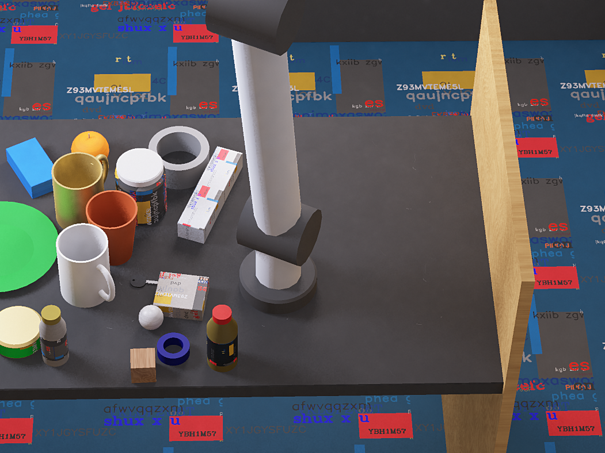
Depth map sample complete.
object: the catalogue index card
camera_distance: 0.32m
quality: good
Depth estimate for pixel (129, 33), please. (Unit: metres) Roughly 4.89m.
